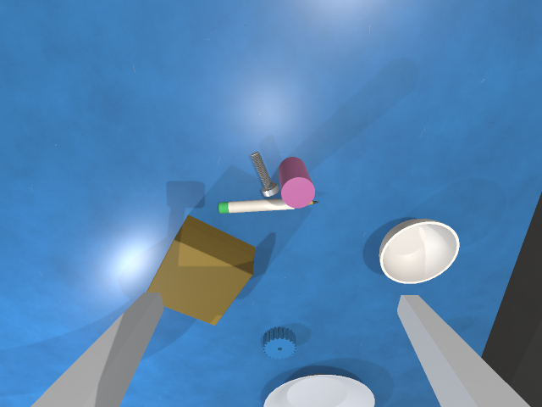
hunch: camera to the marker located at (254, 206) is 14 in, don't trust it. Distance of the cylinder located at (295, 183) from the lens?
8.9 in

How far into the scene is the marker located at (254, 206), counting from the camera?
11.5 in

